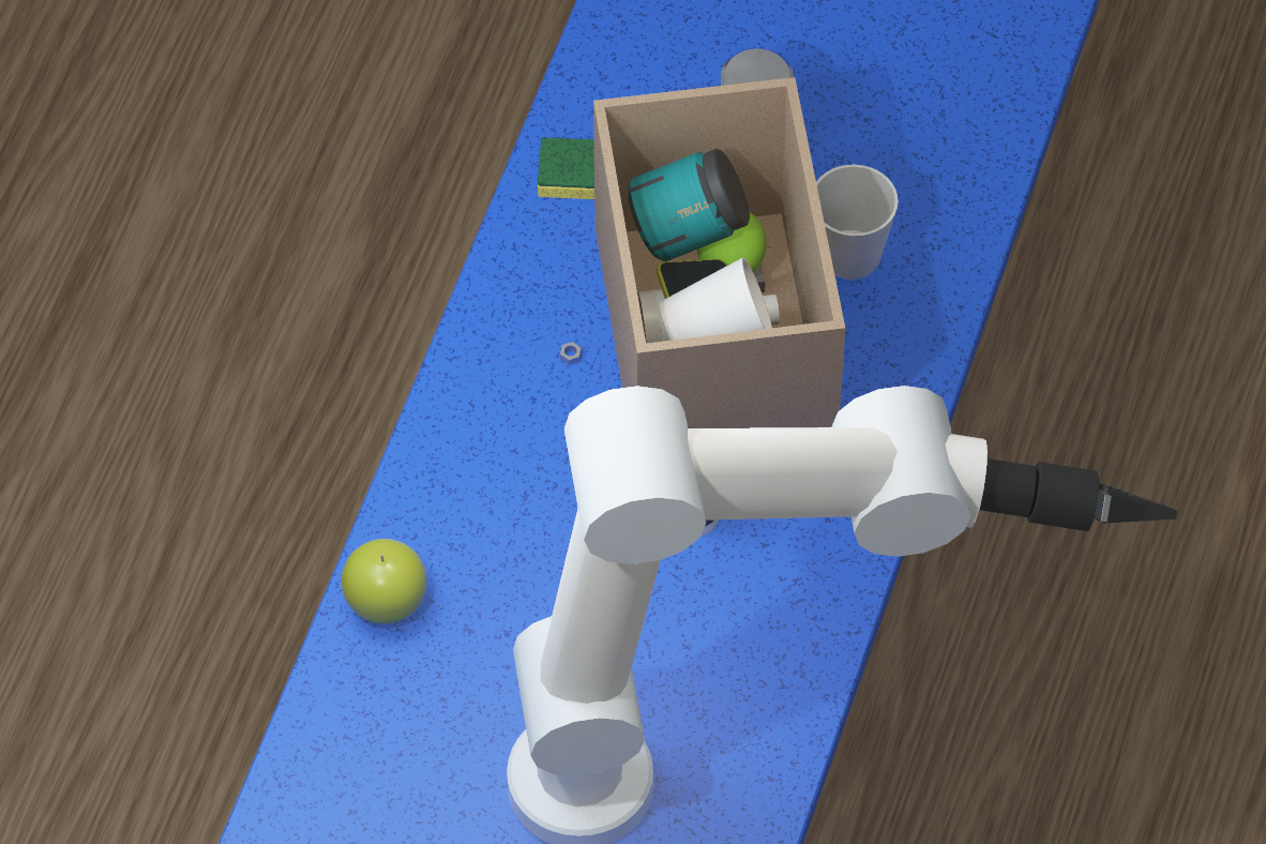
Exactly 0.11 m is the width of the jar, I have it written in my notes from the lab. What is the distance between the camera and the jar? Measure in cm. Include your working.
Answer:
Actual size ≈ 11.0 cm, as given
Edge pixels: (636, 224), (740, 183)
Apparent size = sqrt((740 - 636)^2 + (224 - 183)^2) = 112 px
Focal length ≈ 4930 px
Depth = focal length * actual size / apparent size = 4930 * 11.0 / 112 = 484.2 cm
